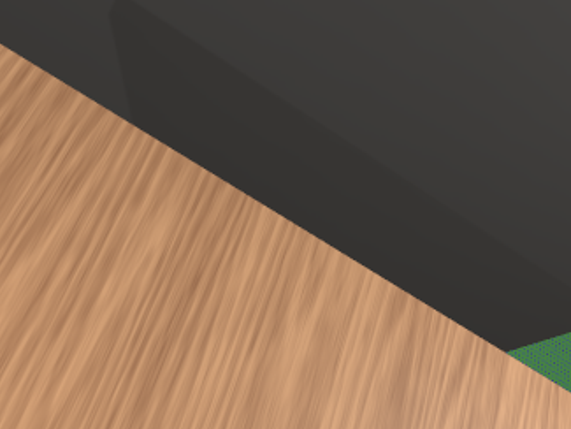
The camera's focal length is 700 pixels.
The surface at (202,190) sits 0.44 m from the camera.
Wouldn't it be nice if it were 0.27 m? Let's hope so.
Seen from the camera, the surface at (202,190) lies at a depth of 0.44 m.
